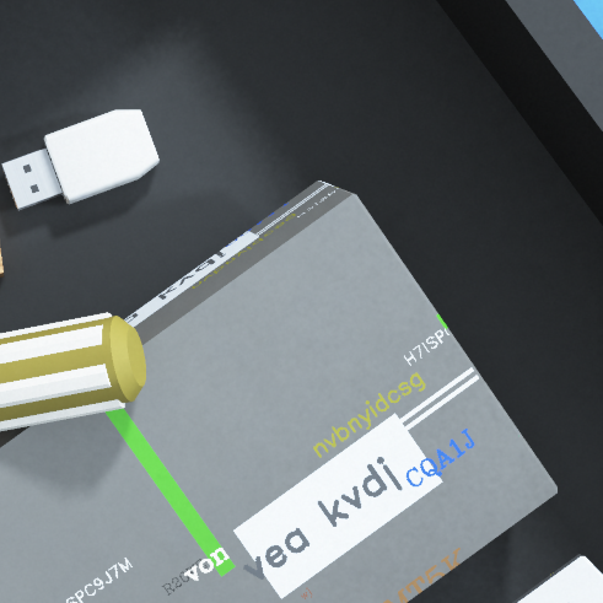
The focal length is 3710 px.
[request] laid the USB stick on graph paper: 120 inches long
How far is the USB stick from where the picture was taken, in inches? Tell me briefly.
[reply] 35.8 inches, roughly.
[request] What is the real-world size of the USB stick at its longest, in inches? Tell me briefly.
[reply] It looks closer to 1.5 inches, so I'd double-check that 120 inches.
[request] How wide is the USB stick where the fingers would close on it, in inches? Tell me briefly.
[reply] About 0.7 inches across.
